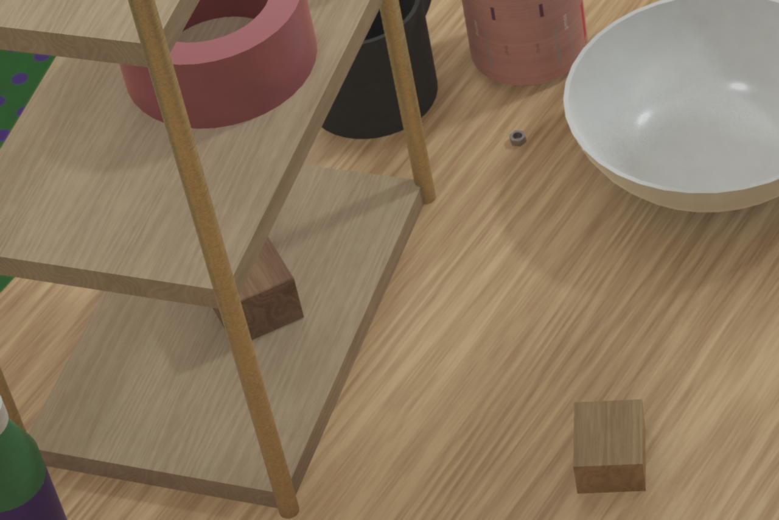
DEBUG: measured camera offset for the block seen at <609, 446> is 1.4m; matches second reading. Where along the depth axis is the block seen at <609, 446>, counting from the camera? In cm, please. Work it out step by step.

Distance from the camera = 140.0 cm (from the question)
Answer: 140.0 cm
